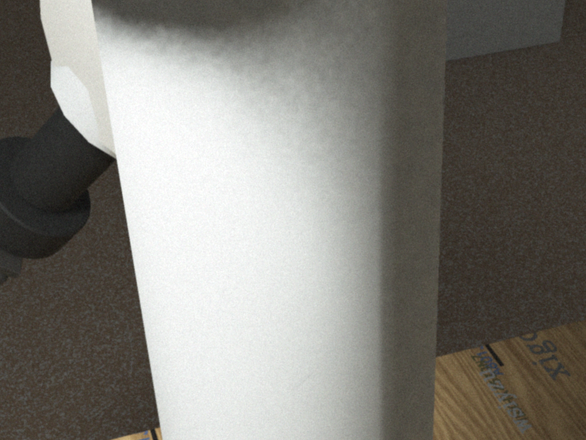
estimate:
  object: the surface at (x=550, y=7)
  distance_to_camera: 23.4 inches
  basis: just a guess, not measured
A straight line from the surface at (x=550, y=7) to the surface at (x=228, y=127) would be 115.1 inches long.
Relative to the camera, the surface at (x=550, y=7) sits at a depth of 116.6 inches.
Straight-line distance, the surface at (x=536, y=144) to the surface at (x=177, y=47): 95.9 inches.
